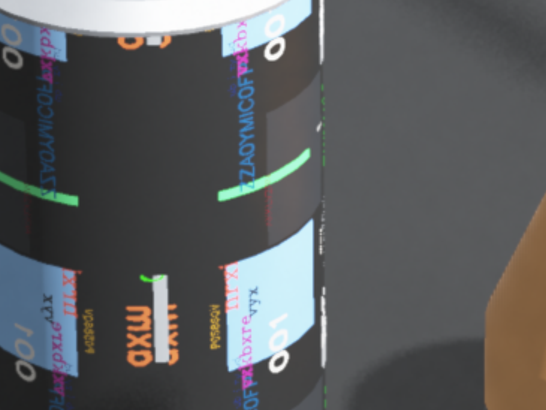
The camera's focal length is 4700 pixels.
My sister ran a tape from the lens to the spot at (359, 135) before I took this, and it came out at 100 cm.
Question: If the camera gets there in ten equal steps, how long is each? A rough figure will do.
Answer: 10 cm.

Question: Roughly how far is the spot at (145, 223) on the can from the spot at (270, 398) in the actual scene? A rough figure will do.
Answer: 5 cm.

